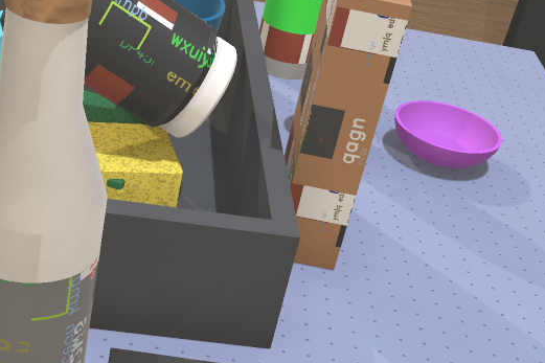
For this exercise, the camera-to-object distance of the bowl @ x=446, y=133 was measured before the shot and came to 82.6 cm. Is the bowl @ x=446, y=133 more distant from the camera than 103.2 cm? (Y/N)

N.

